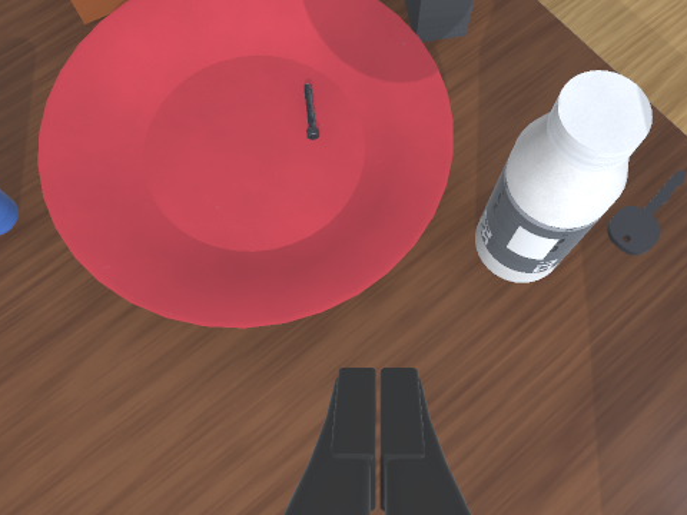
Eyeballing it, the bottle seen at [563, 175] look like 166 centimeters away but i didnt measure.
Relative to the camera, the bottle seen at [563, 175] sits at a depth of 22 centimeters.
